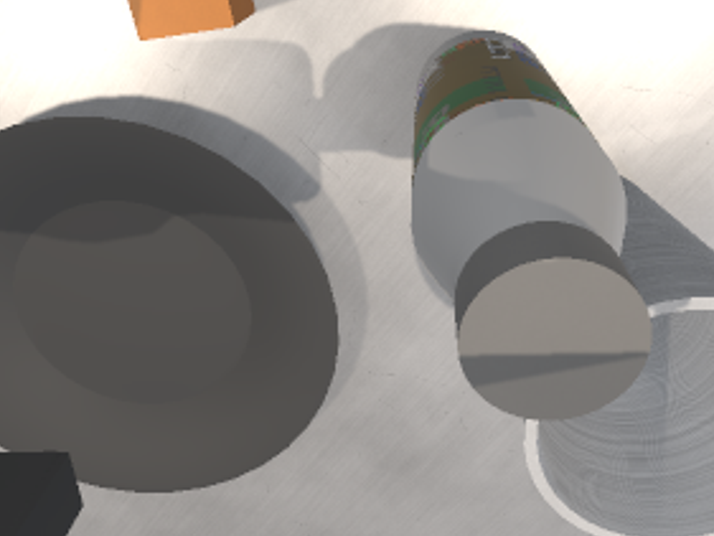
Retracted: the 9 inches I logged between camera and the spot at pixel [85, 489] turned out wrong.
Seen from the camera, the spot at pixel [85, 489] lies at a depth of 13 inches.
